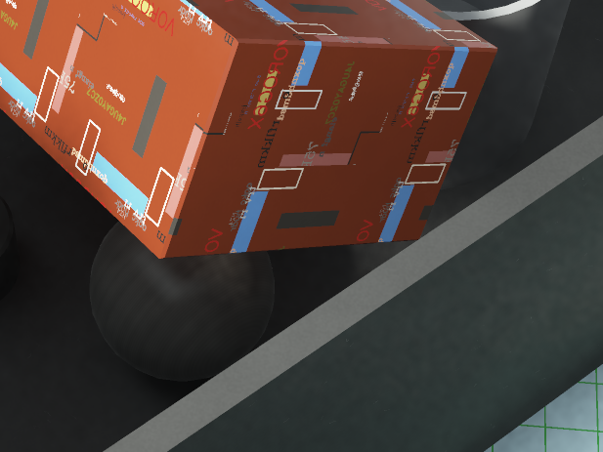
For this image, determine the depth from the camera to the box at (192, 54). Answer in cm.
41.5 cm or so.
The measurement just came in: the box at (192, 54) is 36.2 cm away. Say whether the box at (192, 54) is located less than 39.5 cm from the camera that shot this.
Yes.
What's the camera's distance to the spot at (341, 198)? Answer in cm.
It's 40 cm away.
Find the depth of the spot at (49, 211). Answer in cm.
The depth is 50.1 cm.
